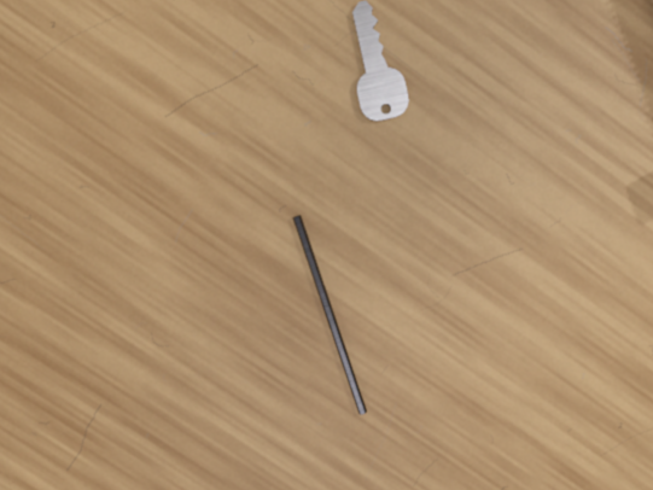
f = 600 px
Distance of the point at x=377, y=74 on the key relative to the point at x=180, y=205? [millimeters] 92mm
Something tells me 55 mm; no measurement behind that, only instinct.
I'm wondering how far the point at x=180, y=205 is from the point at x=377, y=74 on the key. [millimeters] 92mm
